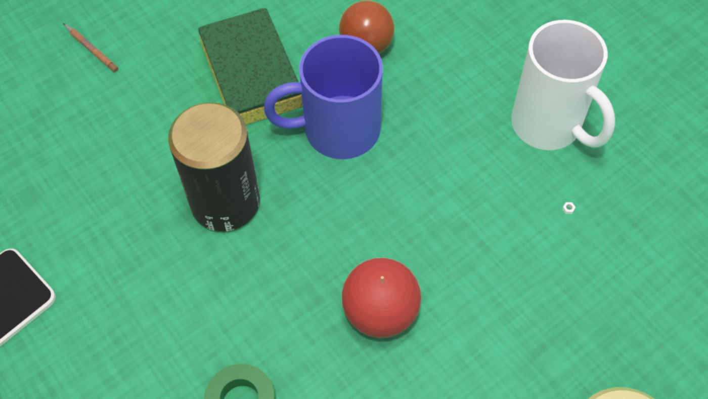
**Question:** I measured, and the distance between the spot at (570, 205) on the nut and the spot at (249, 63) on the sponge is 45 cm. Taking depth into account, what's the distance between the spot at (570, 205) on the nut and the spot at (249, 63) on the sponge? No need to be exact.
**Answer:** 45 cm

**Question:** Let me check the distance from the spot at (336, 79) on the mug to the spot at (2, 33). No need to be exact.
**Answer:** 48 cm

